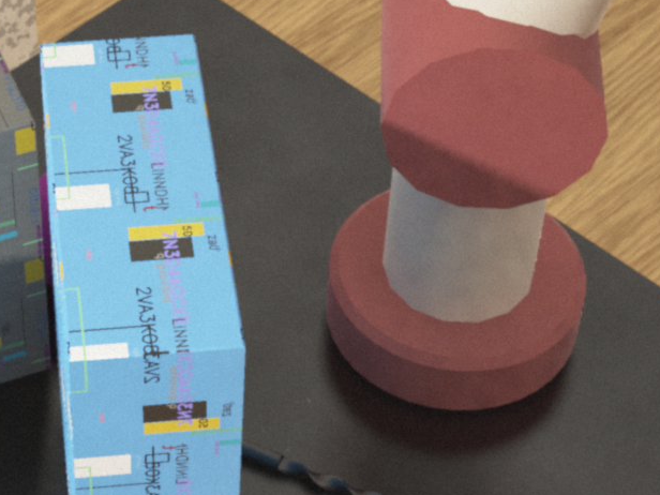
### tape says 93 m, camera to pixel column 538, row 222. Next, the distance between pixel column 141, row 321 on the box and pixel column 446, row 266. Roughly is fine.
24 centimetres

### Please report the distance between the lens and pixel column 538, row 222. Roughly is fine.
It looks closer to 93 centimetres, so I'd double-check that 93 m.

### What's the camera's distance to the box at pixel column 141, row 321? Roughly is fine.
71 centimetres

